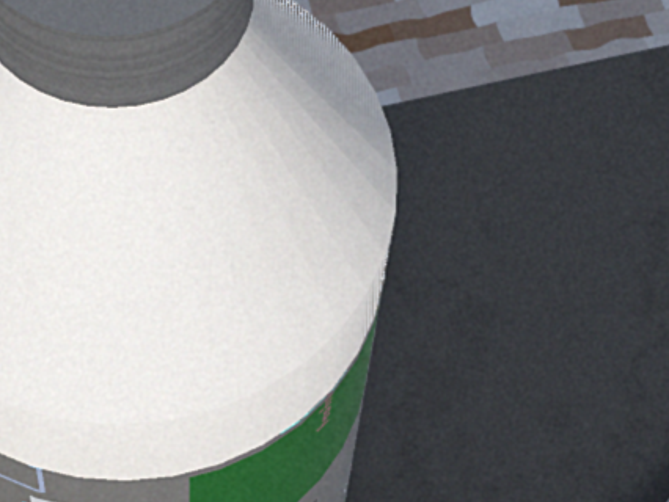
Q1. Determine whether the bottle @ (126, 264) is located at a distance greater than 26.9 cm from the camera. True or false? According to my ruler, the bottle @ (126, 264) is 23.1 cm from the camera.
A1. False

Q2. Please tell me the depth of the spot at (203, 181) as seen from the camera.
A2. About 22.9 cm

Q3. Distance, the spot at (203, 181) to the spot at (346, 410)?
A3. About 6 cm

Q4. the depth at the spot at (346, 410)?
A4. About 28 cm

